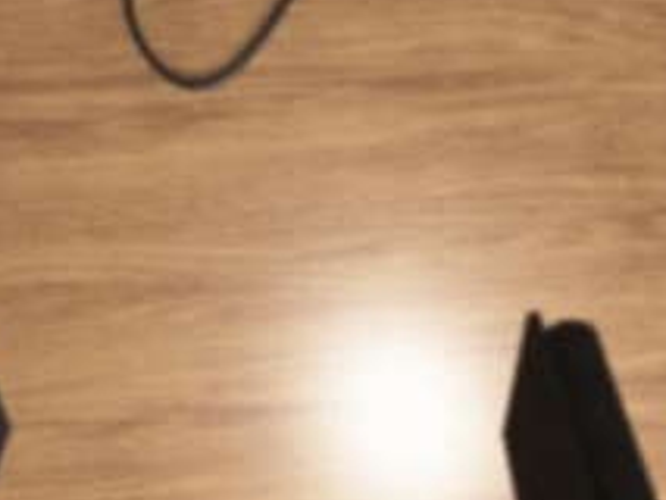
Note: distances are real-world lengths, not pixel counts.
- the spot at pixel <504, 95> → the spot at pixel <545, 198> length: 5.7 cm
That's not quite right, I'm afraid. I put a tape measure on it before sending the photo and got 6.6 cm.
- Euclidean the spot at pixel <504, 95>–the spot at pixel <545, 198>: 6.6 cm
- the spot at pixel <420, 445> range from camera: 49 cm
